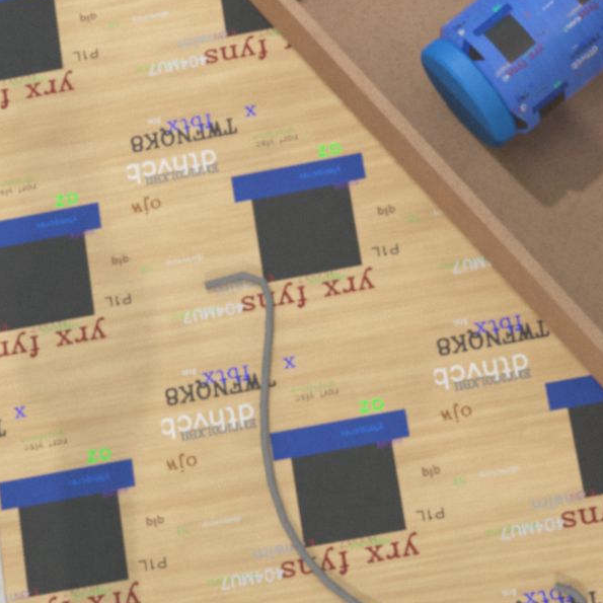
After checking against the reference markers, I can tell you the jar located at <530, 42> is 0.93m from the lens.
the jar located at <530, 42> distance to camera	0.93m
